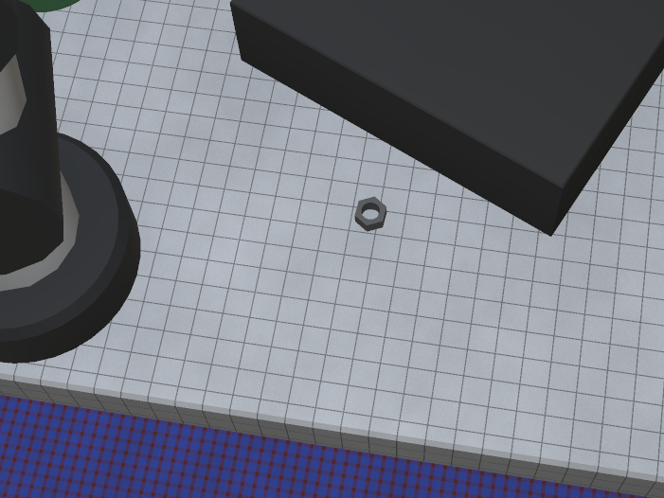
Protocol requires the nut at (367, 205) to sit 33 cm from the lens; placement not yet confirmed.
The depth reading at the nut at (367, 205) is 60 cm.
